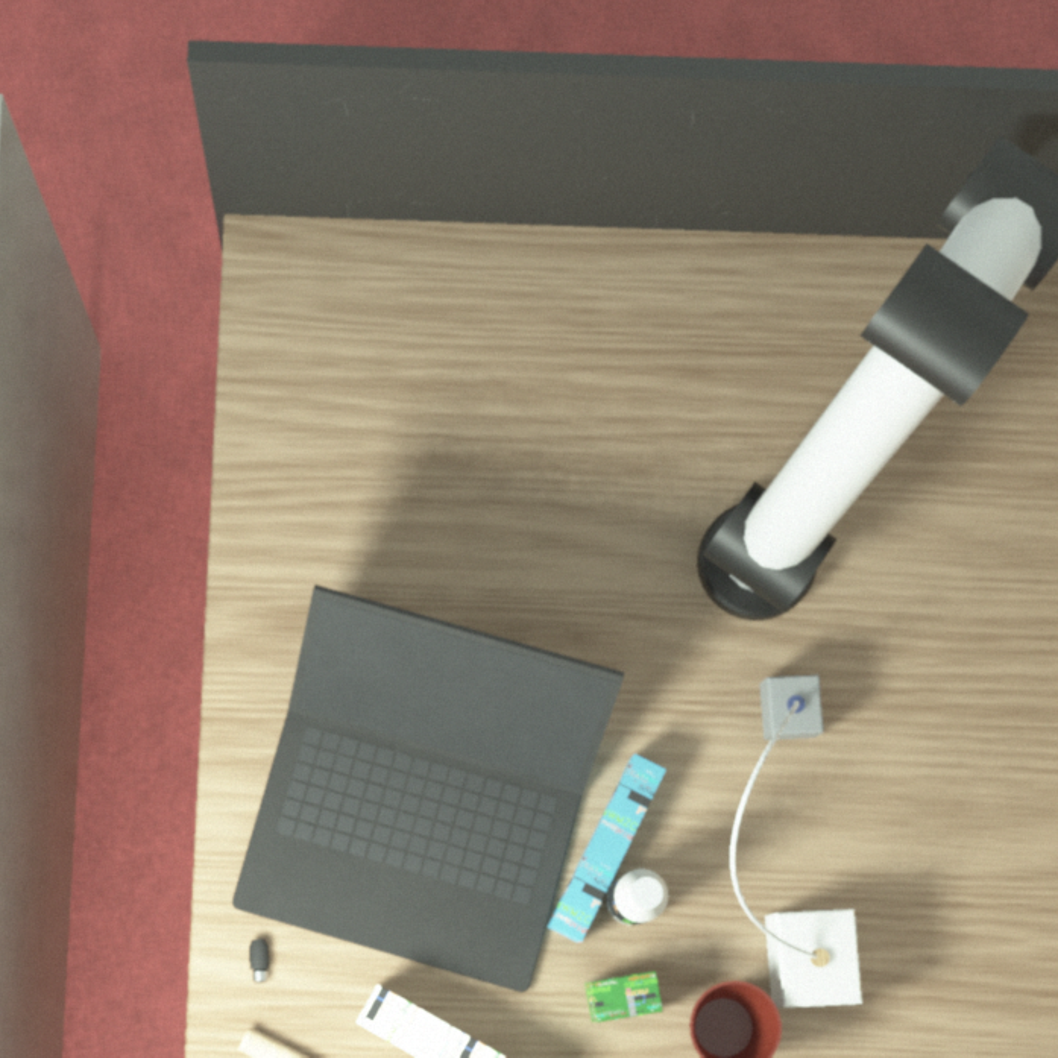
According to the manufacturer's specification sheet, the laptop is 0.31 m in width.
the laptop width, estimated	0.31 m
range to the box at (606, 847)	2.72 m
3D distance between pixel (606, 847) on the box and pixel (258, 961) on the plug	0.37 m
